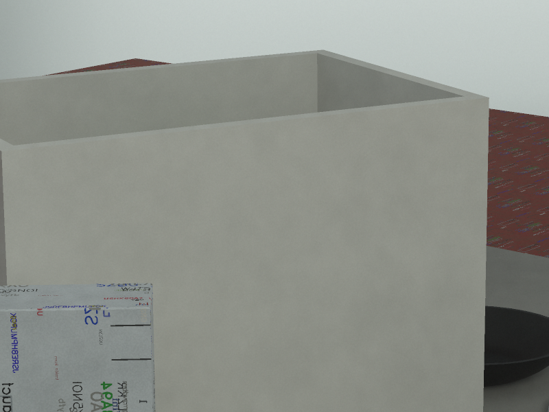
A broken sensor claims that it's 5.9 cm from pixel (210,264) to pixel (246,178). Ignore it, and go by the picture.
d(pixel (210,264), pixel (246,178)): 5.1 cm.
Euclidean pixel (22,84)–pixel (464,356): 31.8 cm.
